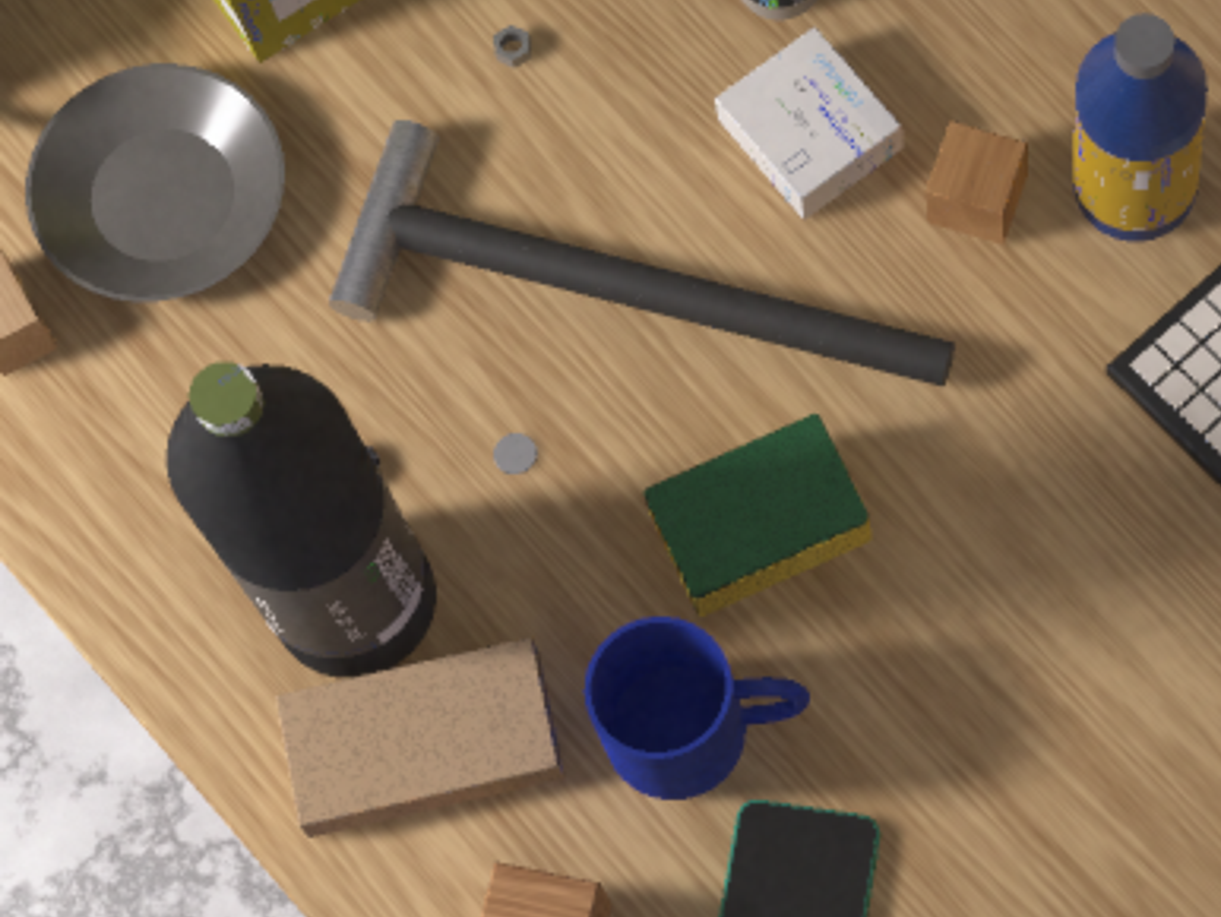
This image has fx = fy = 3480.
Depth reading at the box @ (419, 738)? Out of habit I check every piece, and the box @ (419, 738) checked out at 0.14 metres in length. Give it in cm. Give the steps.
Actual size ≈ 14.0 cm, as given
Opposite edges: (289, 767), (548, 707)
Size in the image = √((548 - 289)² + (767 - 707)²) = 266 px
Distance from the camera = focal length · actual size / size in the image = 3480 · 14.0 / 266 = 183.2 cm
